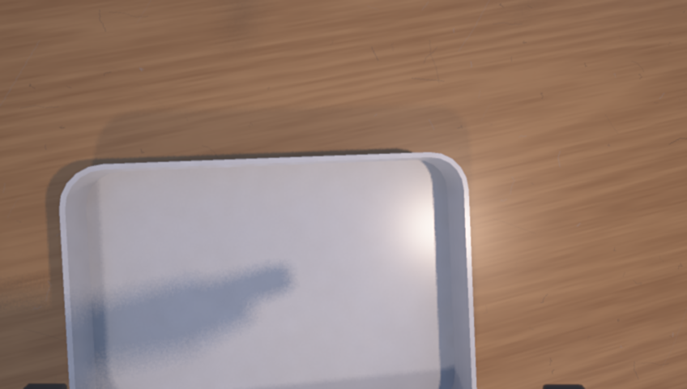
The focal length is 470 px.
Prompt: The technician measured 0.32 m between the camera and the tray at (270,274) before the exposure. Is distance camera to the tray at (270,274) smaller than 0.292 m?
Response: No

